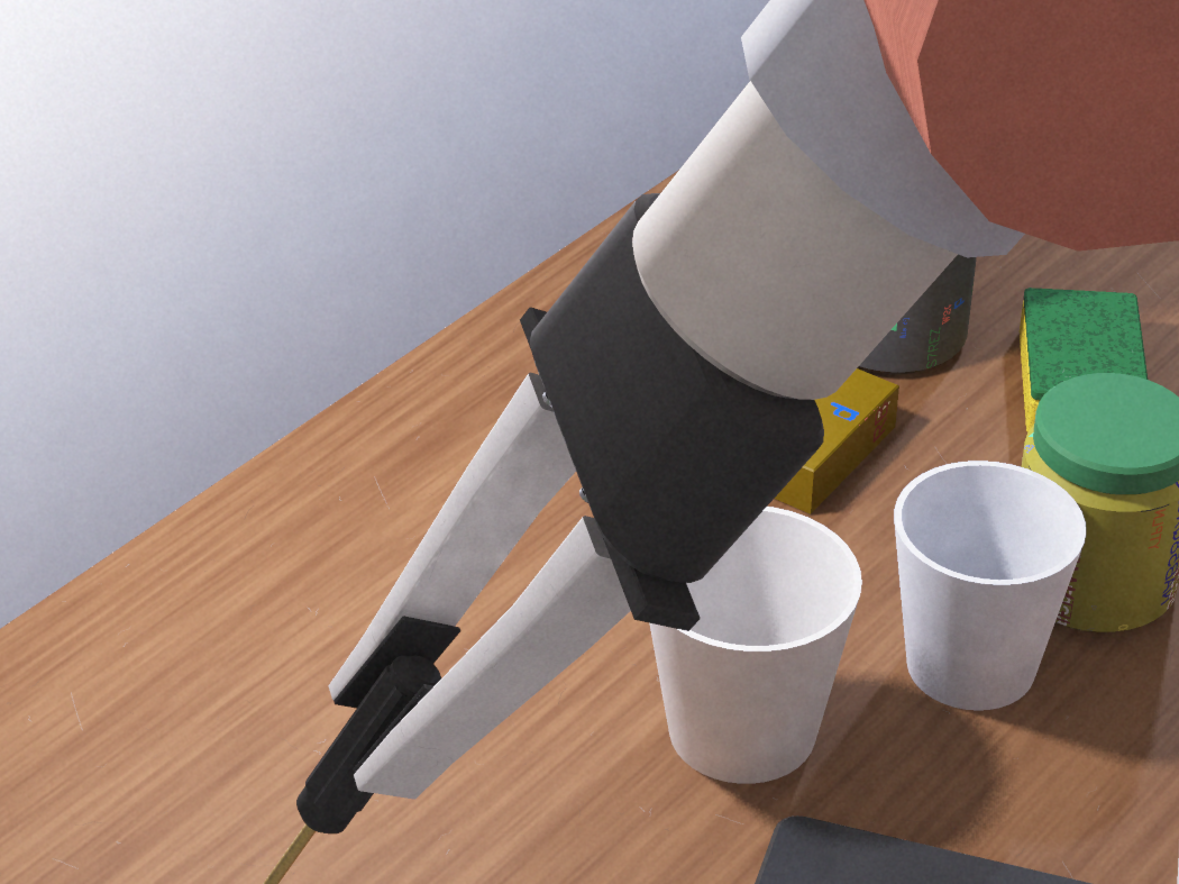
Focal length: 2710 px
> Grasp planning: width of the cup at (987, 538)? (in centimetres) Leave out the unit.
7.1
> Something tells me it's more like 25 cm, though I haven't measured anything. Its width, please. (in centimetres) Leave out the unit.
7.1
